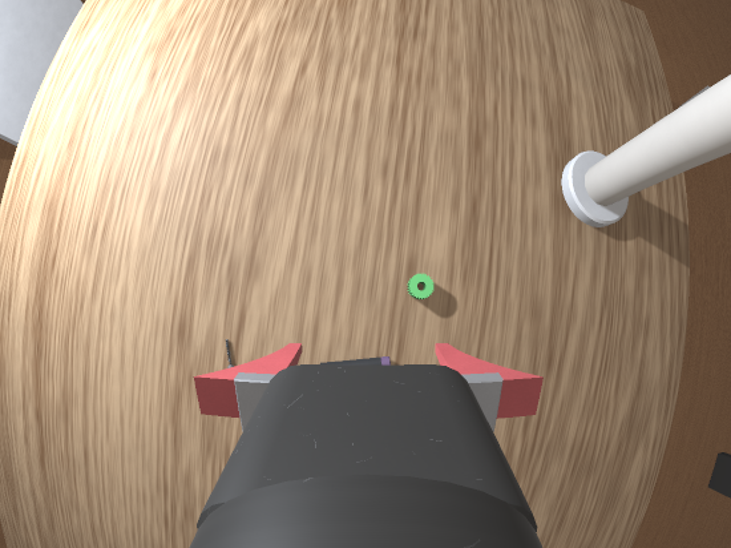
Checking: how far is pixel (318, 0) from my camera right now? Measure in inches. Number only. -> 16.4
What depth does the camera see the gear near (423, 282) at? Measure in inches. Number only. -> 14.2
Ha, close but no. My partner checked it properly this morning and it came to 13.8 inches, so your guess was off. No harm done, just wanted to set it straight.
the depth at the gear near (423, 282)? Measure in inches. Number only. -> 13.8
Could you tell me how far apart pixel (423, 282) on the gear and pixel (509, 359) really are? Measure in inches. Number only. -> 4.8
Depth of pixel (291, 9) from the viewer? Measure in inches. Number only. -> 15.9
